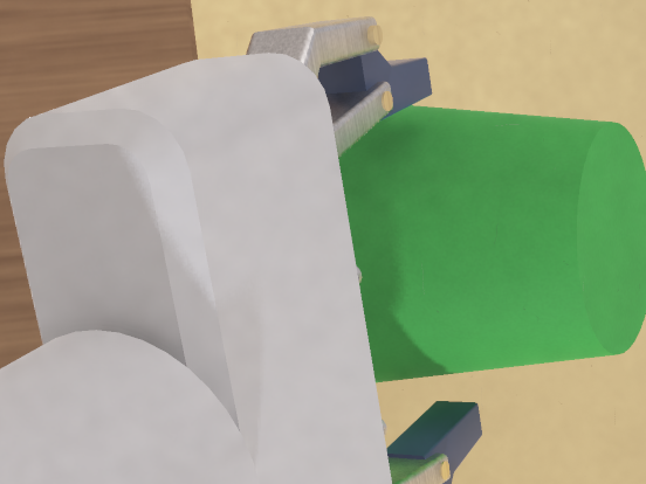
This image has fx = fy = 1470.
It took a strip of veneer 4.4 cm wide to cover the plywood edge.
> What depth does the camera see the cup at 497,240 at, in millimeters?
339mm
